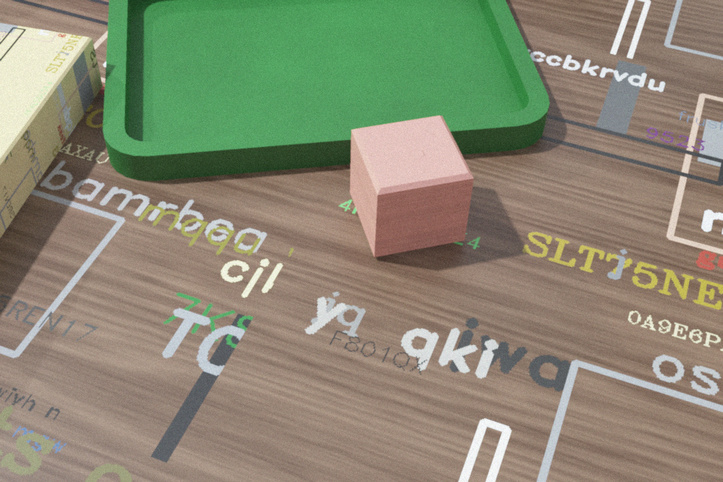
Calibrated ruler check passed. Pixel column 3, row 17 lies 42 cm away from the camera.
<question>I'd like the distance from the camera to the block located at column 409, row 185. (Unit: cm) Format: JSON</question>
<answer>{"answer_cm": 30.7}</answer>
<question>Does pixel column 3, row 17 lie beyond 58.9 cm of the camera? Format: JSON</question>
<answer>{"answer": false}</answer>
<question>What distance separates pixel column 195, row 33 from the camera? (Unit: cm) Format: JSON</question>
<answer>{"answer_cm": 40.9}</answer>
